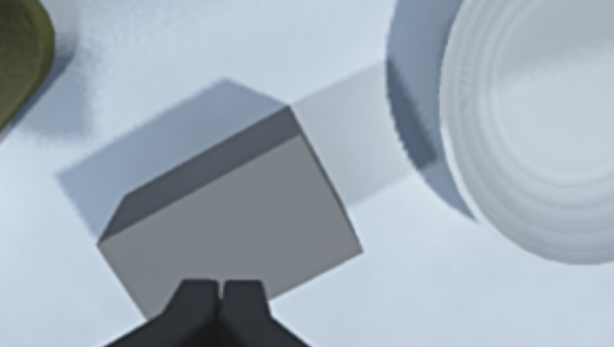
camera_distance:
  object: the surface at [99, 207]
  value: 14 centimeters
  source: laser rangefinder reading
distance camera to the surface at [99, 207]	14 centimeters
